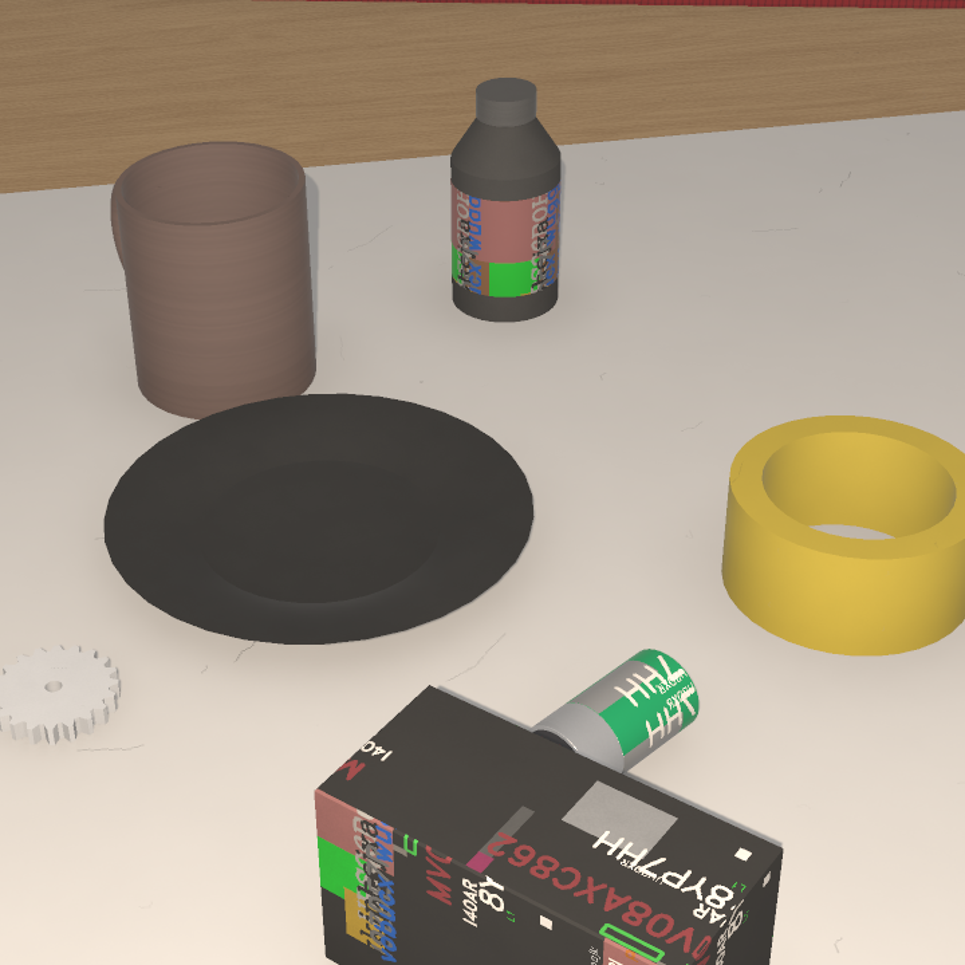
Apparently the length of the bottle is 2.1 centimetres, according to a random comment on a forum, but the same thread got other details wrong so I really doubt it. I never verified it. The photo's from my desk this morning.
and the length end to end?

12.3 centimetres

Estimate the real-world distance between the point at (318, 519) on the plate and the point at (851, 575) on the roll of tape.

23.3 centimetres

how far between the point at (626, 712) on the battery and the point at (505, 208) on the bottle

33.8 centimetres

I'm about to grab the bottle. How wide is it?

5.4 centimetres

